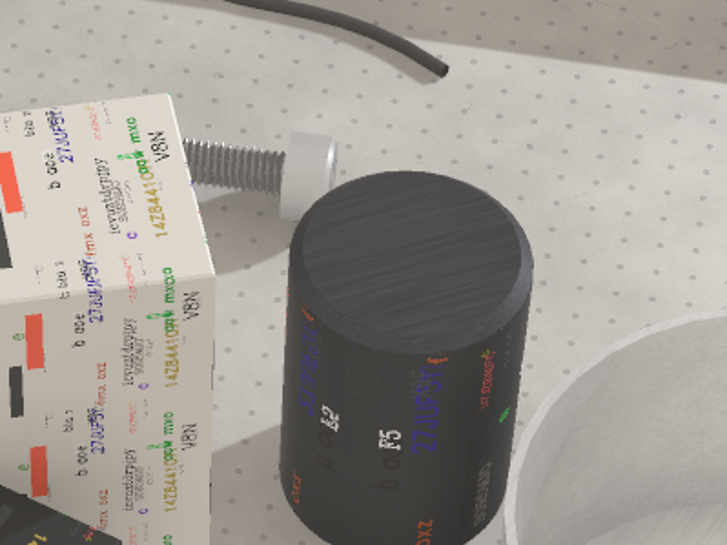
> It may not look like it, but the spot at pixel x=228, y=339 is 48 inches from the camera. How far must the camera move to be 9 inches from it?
39 inches.
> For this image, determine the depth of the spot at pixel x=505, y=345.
43 inches.
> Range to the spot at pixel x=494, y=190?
50 inches.
